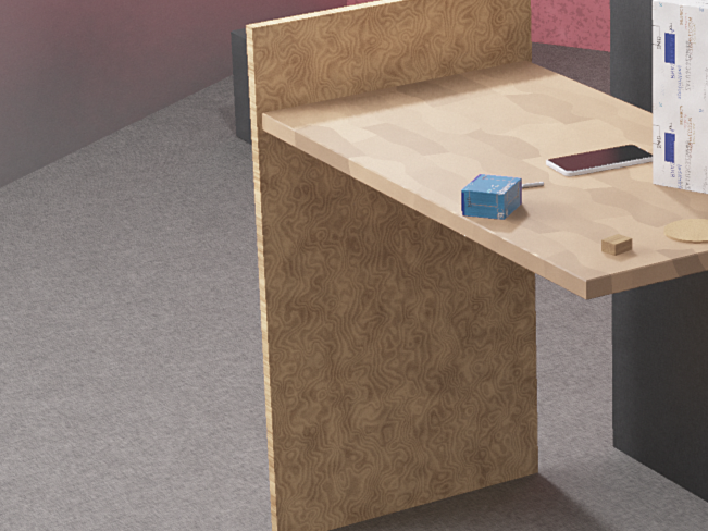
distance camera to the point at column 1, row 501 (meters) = 5.46
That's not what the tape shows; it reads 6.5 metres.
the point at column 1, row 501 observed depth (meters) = 6.5
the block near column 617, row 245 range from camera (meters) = 5.1
